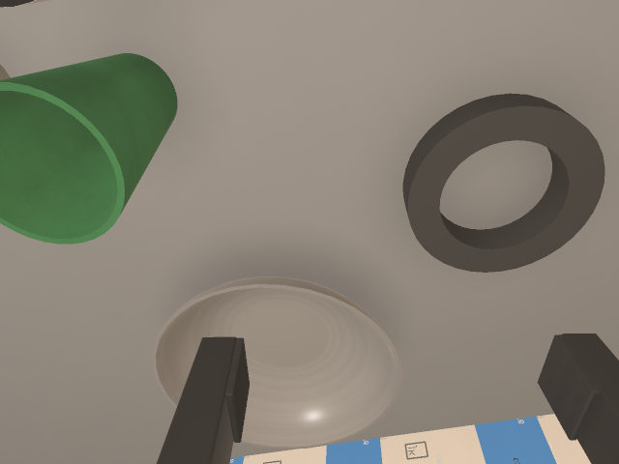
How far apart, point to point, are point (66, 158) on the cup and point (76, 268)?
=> ~14.4 cm
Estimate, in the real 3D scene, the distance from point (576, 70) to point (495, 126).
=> ~5.8 cm
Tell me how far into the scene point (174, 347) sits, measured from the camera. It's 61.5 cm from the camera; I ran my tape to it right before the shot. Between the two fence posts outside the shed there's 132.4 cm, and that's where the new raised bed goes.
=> 61.5 cm
